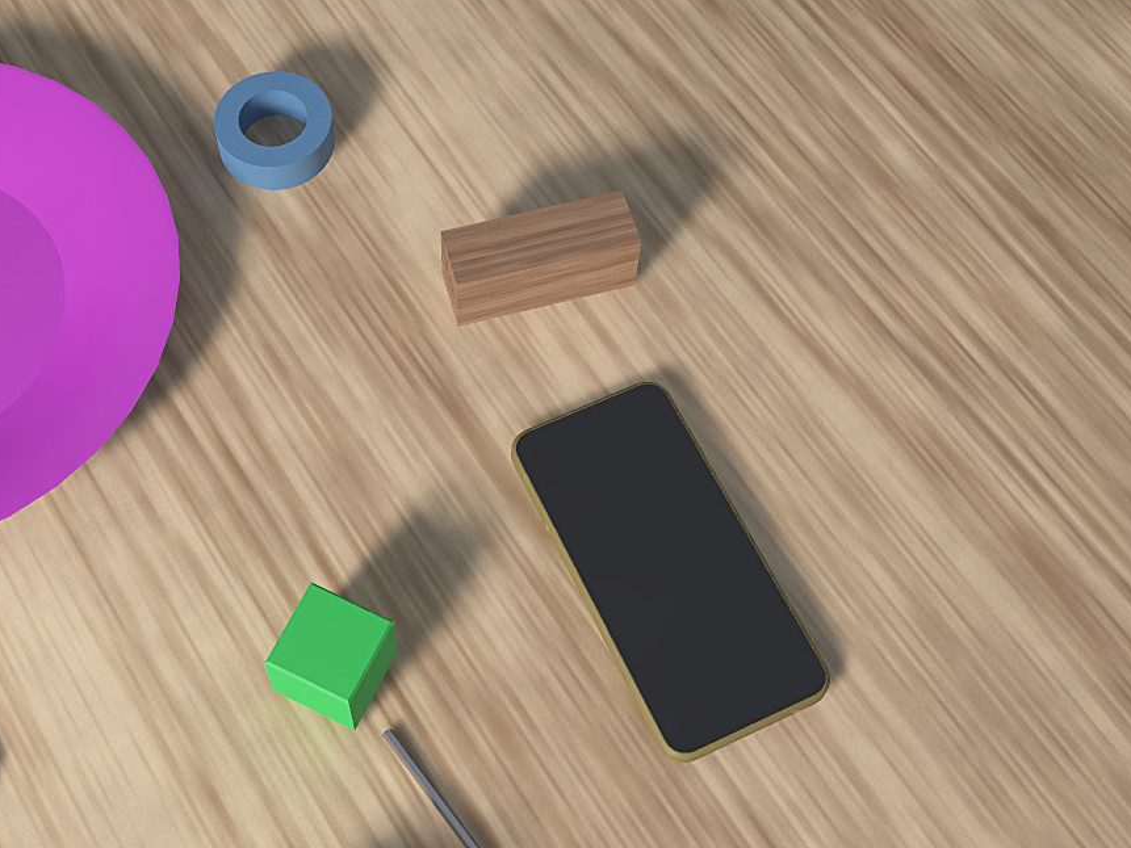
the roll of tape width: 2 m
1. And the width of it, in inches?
I think there's been a mix-up: it looks like 2 in, not 2 m.
